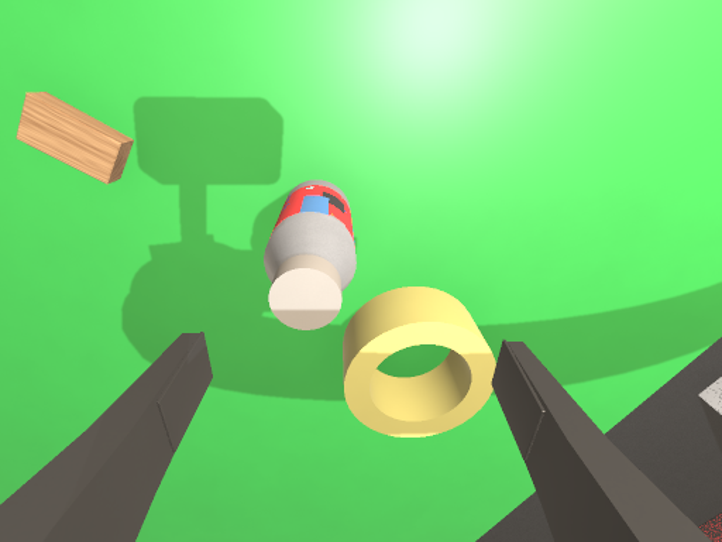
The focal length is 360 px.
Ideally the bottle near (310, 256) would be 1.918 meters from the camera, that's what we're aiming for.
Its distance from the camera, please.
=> Estimated at 0.154 meters.
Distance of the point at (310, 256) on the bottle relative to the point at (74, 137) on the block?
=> 0.167 meters
